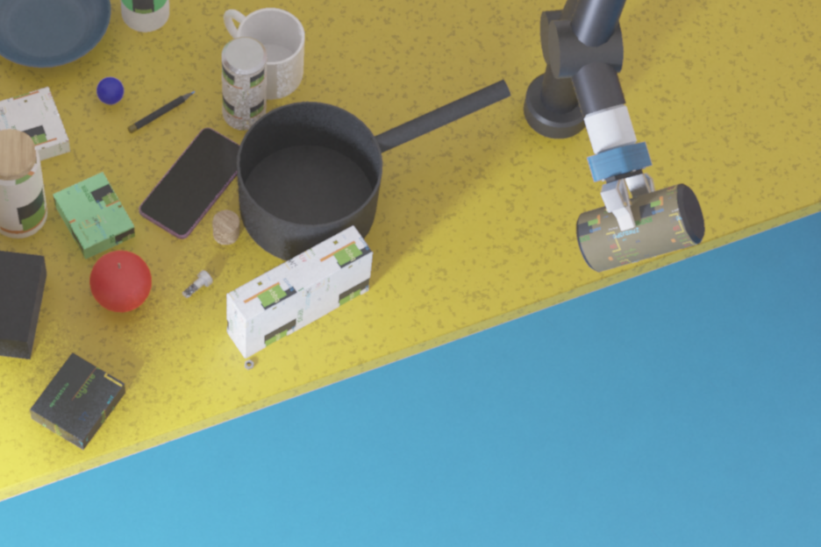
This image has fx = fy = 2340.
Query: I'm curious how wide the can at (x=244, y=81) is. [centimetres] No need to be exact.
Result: ~5 cm
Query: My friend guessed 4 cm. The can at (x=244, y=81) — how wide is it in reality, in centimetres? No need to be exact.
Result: ~5 cm
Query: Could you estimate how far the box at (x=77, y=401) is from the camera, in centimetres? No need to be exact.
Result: ~264 cm
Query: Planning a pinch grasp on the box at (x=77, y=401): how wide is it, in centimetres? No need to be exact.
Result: ~8 cm
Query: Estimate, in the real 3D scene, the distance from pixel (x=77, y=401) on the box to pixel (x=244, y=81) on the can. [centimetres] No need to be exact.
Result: ~43 cm
